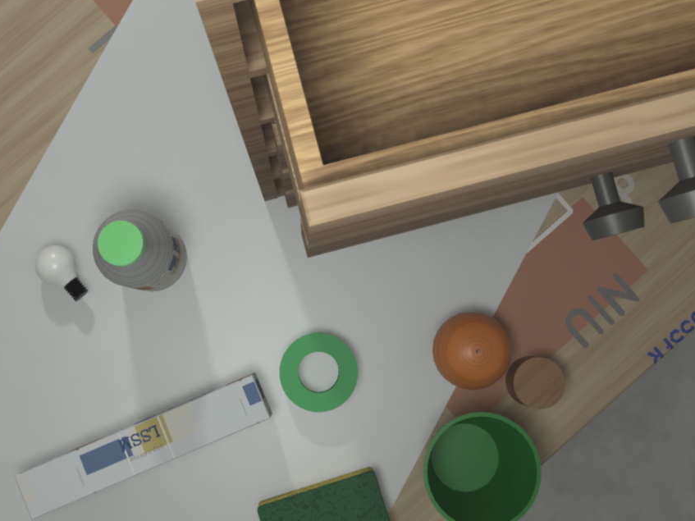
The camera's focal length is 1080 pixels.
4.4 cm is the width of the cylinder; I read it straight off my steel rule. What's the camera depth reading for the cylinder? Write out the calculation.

Actual size = 4.4 cm (as stated)
Edge pixels: (507, 372), (563, 391)
Size in pixels = sqrt((563 - 507)**2 + (391 - 372)**2) = 59 px
Distance = focal length * actual size / size in pixels = 1080 * 4.4 / 59 = 80.5 cm
